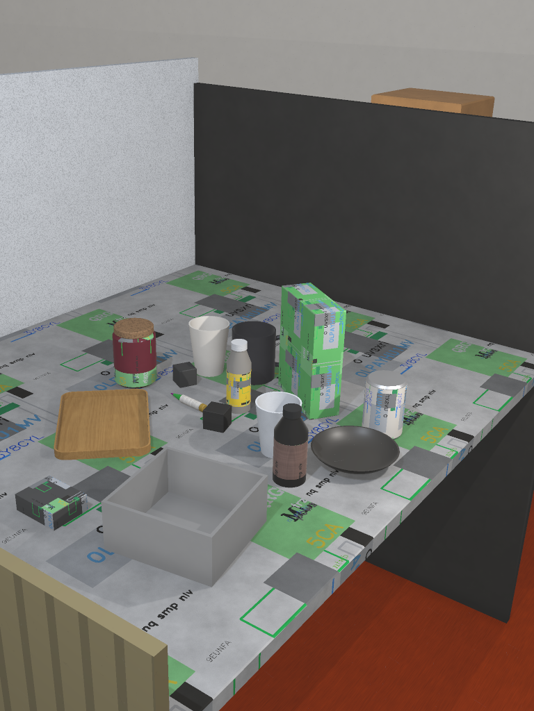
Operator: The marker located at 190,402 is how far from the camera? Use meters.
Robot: Approximately 1.6 metres
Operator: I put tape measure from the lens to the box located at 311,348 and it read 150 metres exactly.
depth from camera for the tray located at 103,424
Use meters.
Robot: Approximately 1.5 metres
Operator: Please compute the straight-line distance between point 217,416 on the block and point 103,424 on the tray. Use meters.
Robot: Approximately 0.2 metres
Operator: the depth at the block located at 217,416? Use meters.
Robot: Approximately 1.5 metres
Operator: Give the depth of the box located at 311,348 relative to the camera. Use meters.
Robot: It looks closer to 1.5 metres, so I'd double-check that 150 metres.
